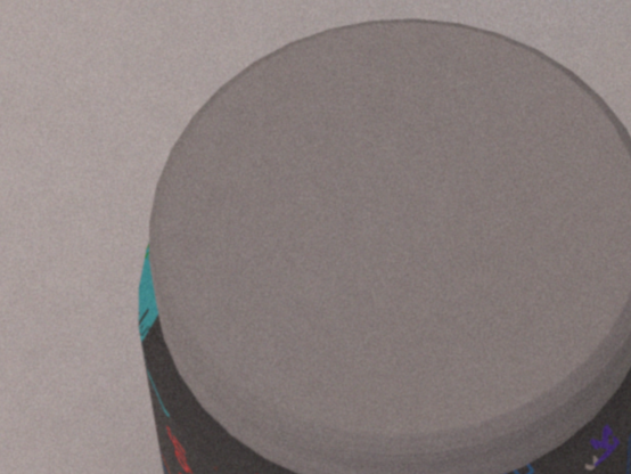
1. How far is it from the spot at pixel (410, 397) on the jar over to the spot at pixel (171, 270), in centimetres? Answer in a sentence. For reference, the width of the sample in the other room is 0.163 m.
A string stretched from the spot at pixel (410, 397) on the jar to the spot at pixel (171, 270) would measure 3.8 cm.
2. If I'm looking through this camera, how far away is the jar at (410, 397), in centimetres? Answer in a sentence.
The jar at (410, 397) has a depth from the camera of 49.6 cm.
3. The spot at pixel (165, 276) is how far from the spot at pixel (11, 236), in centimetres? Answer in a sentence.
In the real scene, the spot at pixel (11, 236) and the spot at pixel (165, 276) are separated by 14 cm, point to point.
